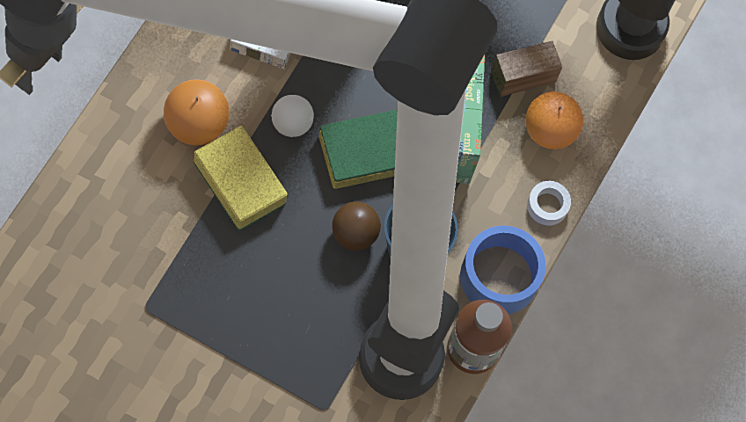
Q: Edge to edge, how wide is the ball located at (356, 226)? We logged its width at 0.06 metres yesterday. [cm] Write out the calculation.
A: True span = 6.0 cm (given)
So the width is 6.0 cm.
